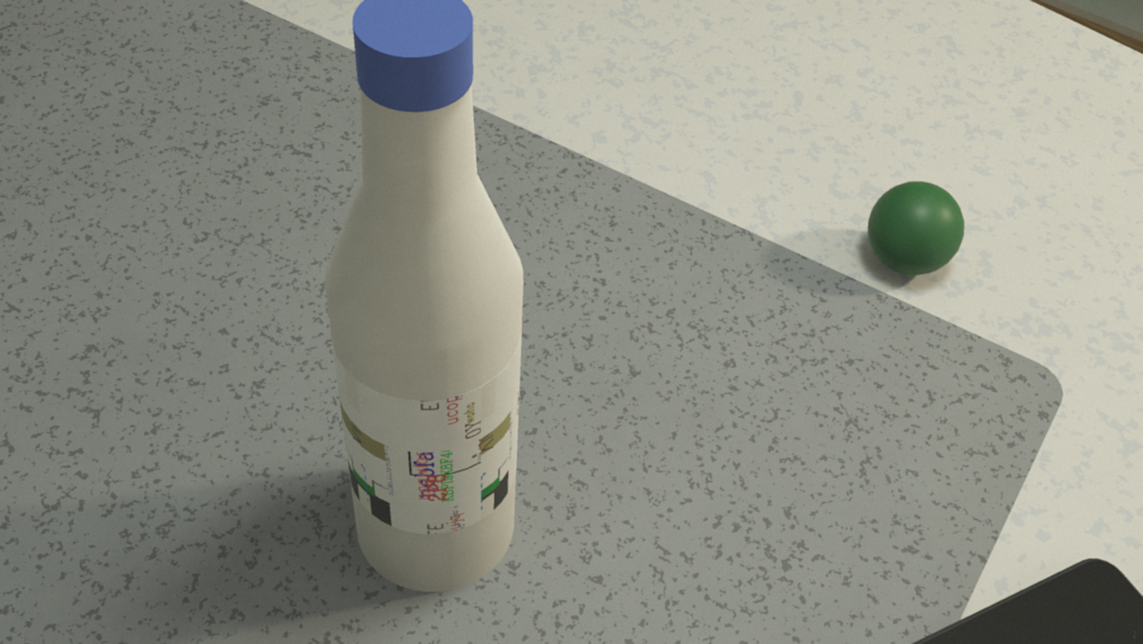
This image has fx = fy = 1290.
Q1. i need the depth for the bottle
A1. 0.366 m.

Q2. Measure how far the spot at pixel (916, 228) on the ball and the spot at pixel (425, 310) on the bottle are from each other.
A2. 0.282 m.

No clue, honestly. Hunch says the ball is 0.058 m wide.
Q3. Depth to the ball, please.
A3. 0.568 m.

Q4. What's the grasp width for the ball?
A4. 0.041 m.

